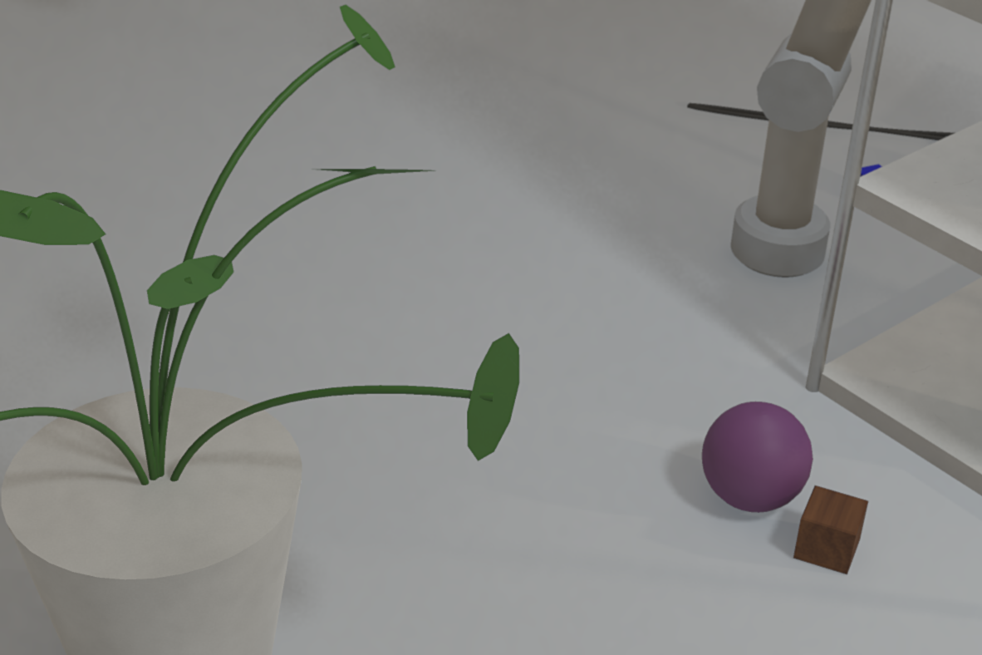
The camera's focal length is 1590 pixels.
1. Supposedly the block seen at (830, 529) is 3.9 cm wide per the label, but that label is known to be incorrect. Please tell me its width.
about 3.5 cm
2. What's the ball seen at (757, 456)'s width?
about 6.5 cm
